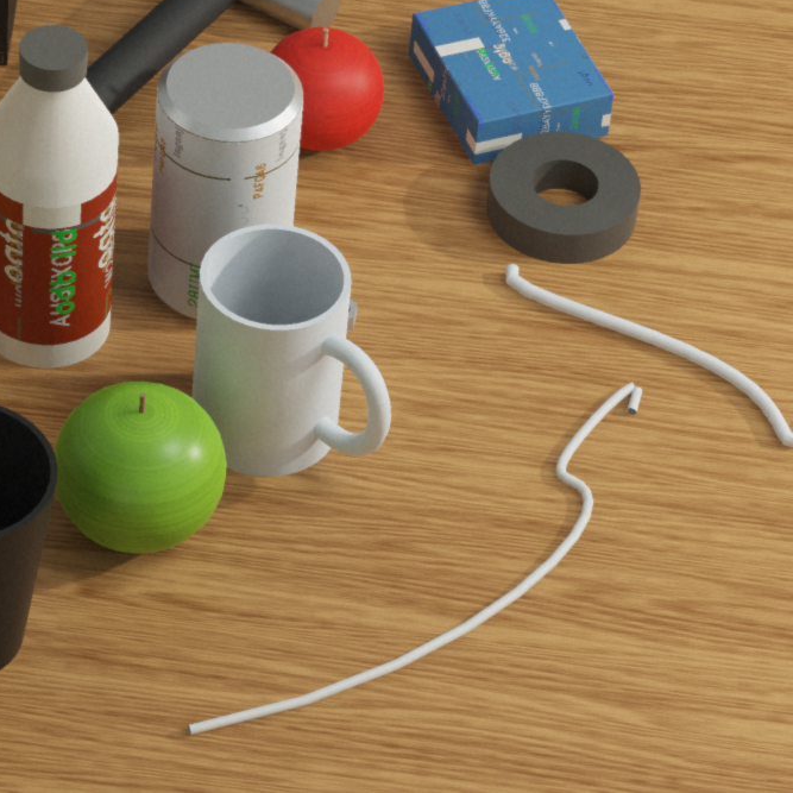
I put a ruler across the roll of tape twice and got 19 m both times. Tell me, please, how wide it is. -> 19 m can't be right. It looks like about 0.07 m.
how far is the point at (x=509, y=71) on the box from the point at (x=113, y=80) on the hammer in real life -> Approximately 0.19 m
